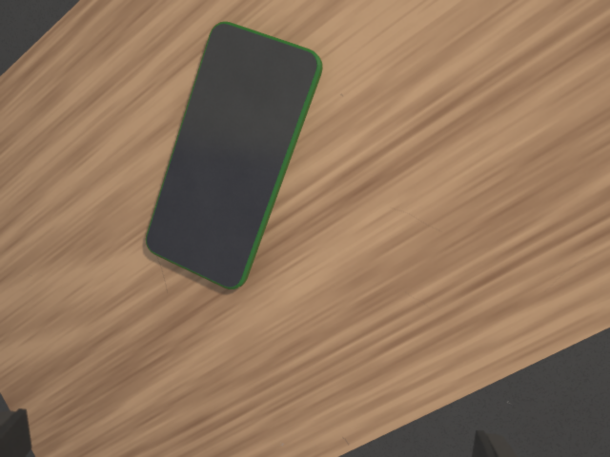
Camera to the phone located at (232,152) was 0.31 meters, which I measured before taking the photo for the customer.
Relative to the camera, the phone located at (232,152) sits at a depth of 0.31 meters.
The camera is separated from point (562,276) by 0.272 meters.
